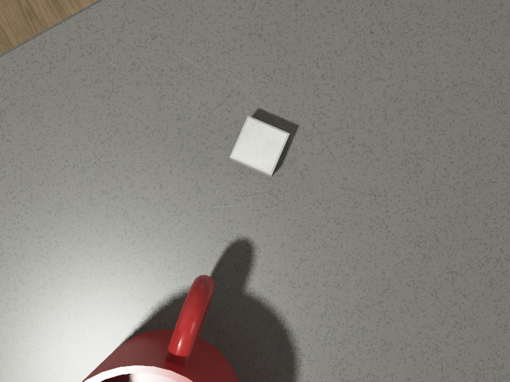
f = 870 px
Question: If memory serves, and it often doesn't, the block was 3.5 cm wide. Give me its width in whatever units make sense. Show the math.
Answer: Depth ≈ 44.0 cm
Edges: (238, 137), (279, 155)
Apparent size = sqrt((279 - 238)^2 + (155 - 137)^2) = 45 px
Actual size = depth * apparent size / focal length = 44.0 * 45 / 870 = 2.3 cm
